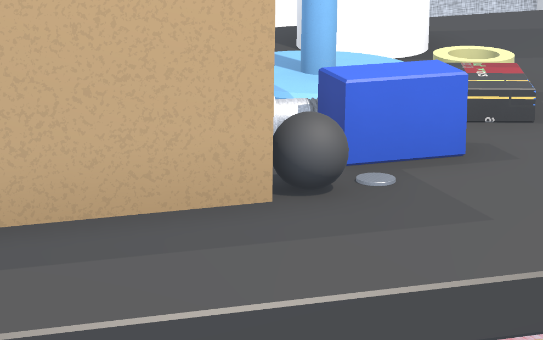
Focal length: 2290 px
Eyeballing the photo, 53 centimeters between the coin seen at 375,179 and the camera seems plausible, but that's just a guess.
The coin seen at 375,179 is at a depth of 117.9 centimeters.
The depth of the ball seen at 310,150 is 114.1 centimeters.
